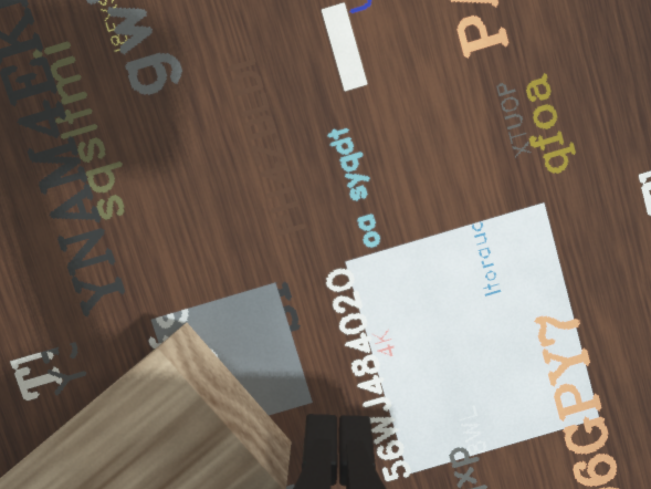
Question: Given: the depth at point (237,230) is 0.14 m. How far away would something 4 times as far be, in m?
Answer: 0.56 m.

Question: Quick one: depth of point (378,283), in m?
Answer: 0.142 m.

